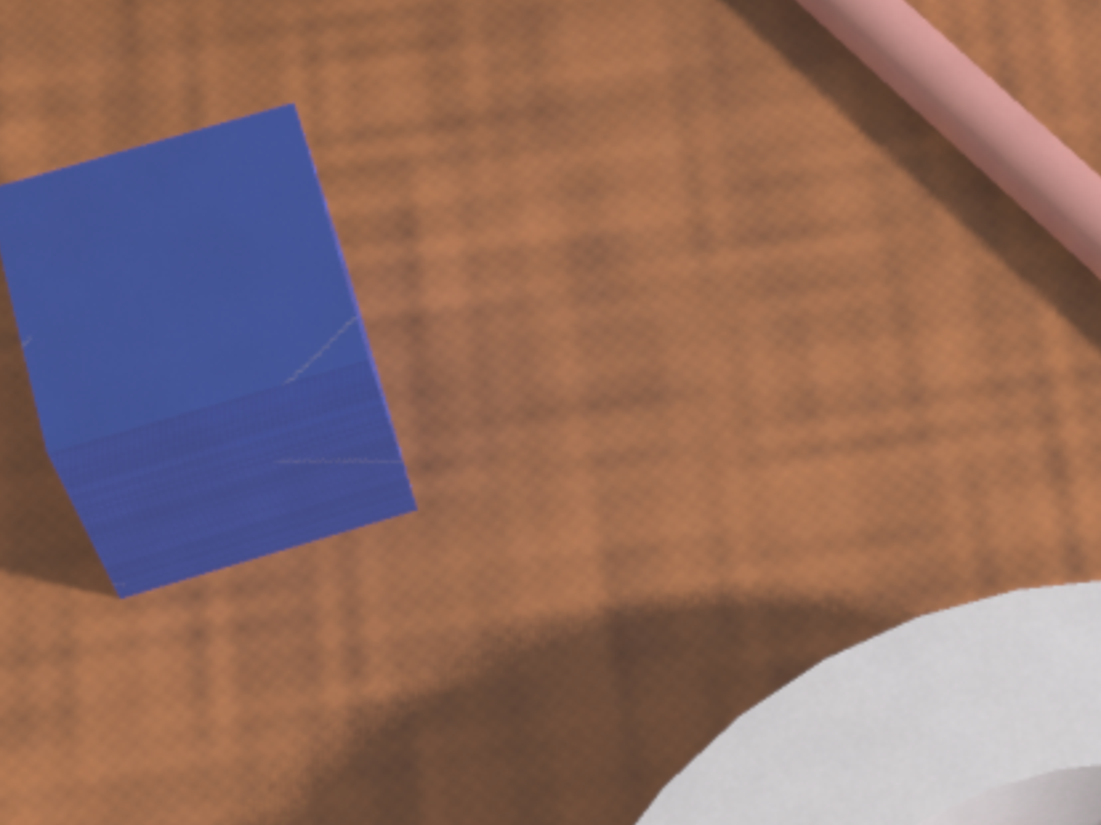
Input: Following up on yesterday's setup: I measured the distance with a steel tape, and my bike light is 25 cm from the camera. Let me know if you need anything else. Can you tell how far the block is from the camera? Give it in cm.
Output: 35.5 cm
